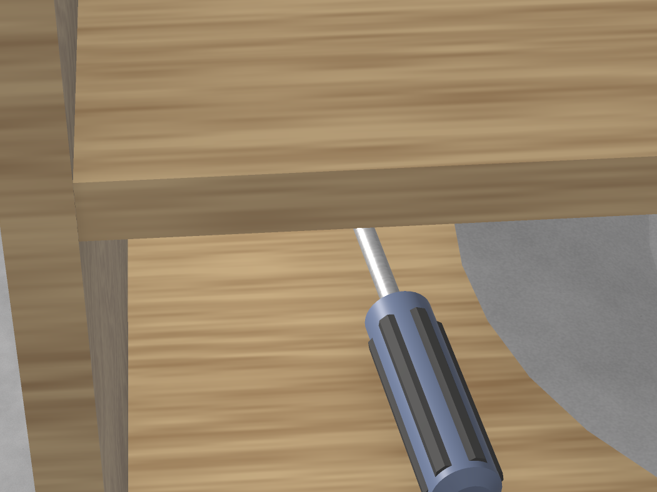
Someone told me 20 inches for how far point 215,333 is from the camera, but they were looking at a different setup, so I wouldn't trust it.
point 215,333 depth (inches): 21.2
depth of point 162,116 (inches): 14.4
